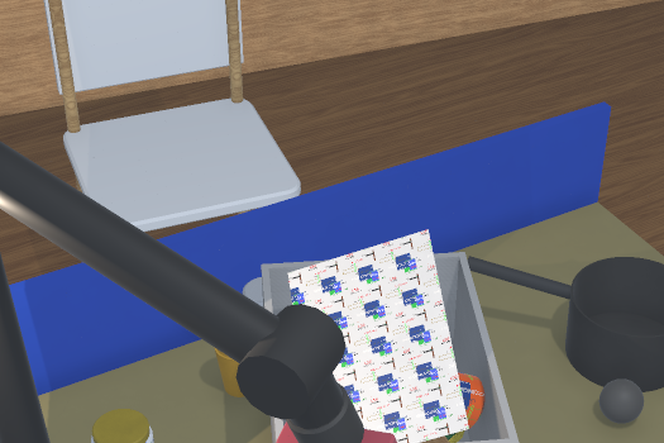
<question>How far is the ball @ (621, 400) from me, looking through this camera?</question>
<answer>About 196 centimetres.</answer>
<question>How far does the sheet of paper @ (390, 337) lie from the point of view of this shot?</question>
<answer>About 178 centimetres.</answer>
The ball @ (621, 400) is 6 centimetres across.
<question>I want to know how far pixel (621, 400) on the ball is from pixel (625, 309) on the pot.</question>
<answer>About 26 centimetres.</answer>
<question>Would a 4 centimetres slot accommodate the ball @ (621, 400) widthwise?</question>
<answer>No.</answer>
